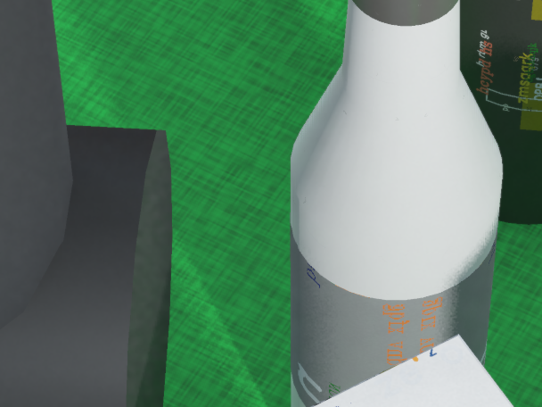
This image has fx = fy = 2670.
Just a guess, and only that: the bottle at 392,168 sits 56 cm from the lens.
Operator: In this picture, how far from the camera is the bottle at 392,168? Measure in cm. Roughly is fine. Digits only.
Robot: 72
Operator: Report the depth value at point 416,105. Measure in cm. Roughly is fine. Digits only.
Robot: 71
